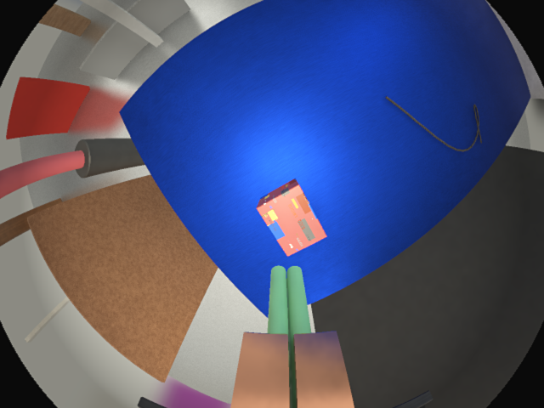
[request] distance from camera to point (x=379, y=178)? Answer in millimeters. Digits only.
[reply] 257
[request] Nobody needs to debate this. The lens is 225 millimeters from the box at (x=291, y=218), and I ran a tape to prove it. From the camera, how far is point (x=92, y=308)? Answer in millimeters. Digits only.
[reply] 238
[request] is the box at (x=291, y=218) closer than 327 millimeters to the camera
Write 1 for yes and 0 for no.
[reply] 1
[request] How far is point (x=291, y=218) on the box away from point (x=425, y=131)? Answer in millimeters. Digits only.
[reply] 287
